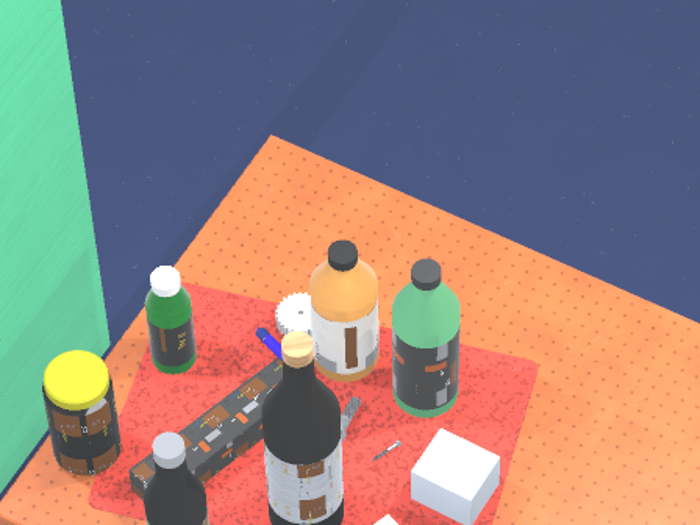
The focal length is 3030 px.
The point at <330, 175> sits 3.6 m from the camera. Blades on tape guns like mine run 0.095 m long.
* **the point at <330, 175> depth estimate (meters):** 3.6
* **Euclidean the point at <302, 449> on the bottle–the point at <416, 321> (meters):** 0.2
